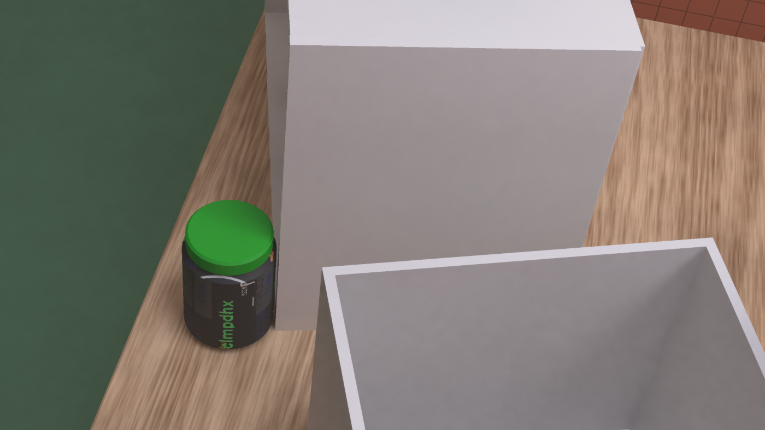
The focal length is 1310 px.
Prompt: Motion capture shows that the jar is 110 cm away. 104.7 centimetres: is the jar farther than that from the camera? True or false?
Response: True

